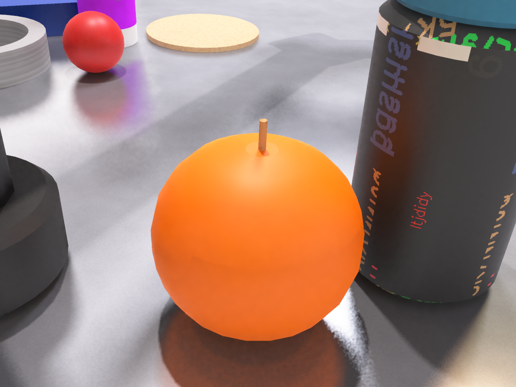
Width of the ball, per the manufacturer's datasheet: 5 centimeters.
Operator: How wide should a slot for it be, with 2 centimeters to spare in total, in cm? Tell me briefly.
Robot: It works out to 7 centimeters.
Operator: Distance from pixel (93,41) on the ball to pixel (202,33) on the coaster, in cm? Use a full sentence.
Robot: The Euclidean distance from pixel (202,33) on the coaster to pixel (93,41) on the ball measures 15 centimeters.
